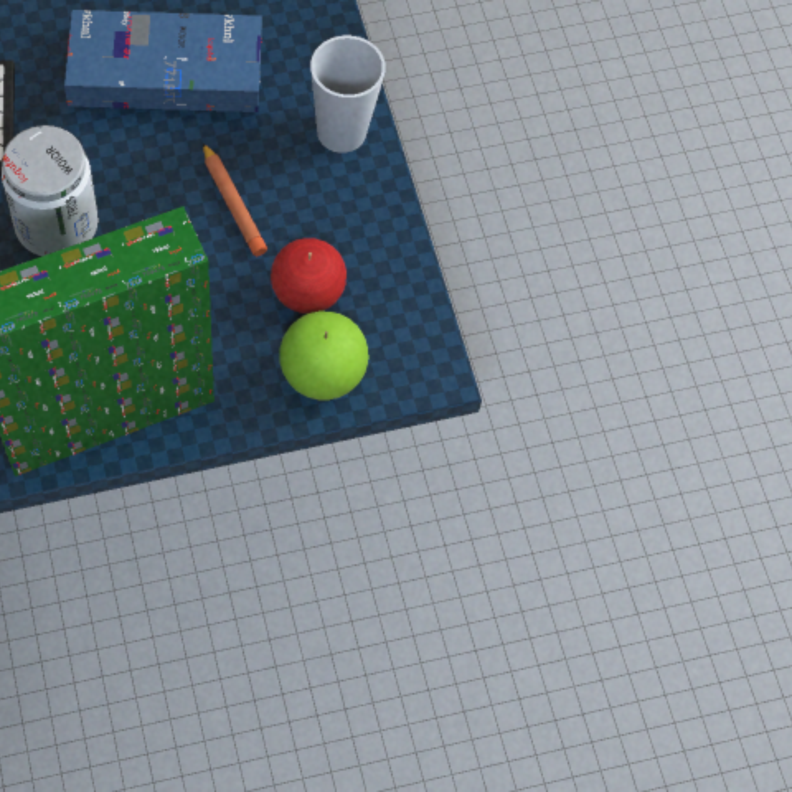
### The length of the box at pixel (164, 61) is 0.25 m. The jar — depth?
1.93 m

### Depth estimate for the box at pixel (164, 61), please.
2.14 m

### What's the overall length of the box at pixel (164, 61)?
0.25 m

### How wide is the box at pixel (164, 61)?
0.13 m

